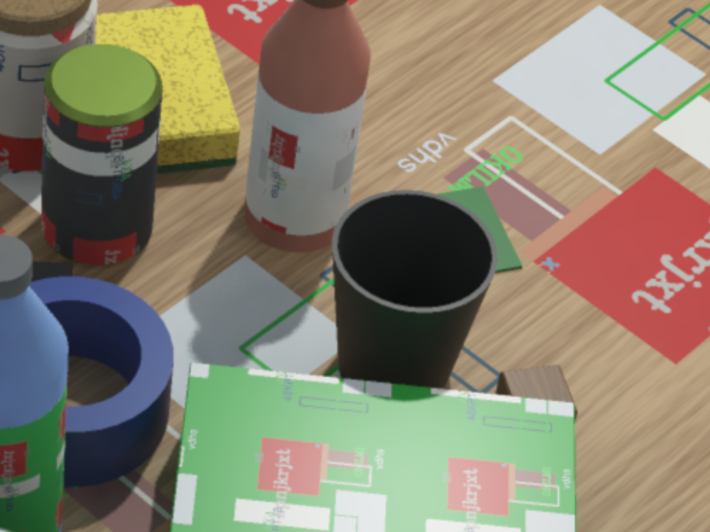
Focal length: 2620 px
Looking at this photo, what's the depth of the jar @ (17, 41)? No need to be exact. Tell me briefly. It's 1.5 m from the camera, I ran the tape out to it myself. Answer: No need to estimate: it's 1.5 m.
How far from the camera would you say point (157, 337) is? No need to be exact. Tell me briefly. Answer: It's 1.4 m away.
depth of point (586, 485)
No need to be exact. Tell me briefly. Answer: The camera is 1.5 m from point (586, 485).
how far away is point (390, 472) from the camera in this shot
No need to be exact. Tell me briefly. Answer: The depth is 1.4 m.
